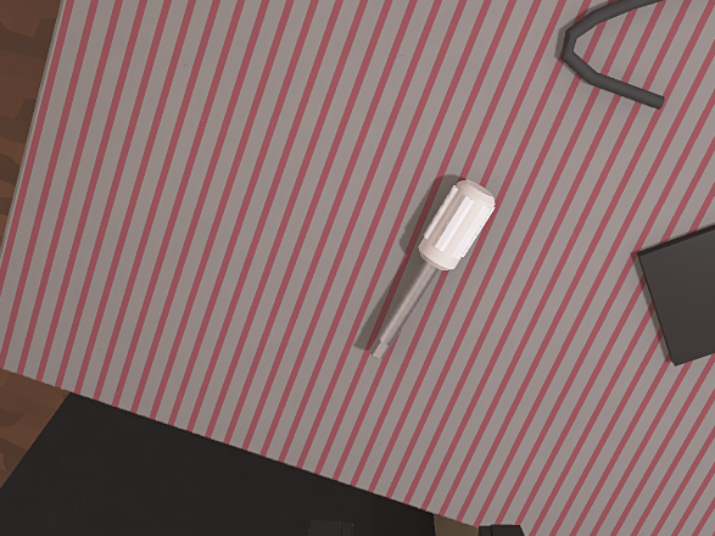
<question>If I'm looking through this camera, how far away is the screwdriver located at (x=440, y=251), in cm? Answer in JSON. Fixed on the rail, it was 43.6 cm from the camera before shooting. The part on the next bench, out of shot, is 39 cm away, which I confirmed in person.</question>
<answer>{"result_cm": 43.6}</answer>
